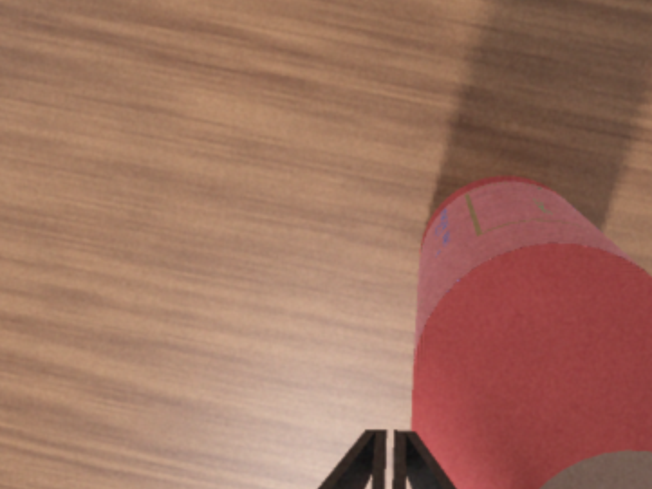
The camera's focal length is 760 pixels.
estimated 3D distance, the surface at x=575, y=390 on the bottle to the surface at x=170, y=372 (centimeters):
19.3
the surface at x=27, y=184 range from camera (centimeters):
26.6
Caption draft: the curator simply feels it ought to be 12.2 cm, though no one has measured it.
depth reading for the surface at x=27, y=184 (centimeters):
26.6
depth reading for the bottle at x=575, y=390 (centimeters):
10.4
